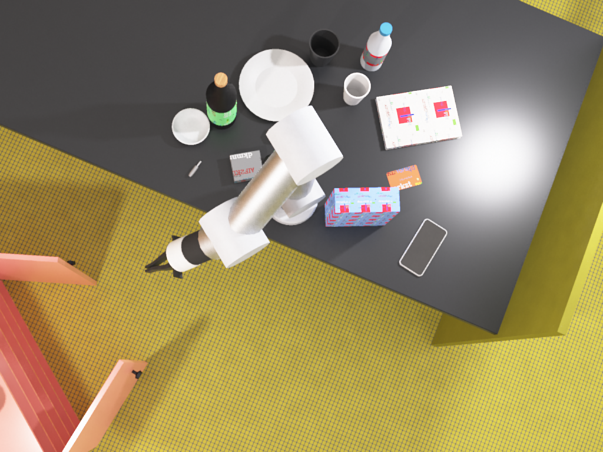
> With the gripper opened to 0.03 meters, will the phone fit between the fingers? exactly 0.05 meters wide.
No
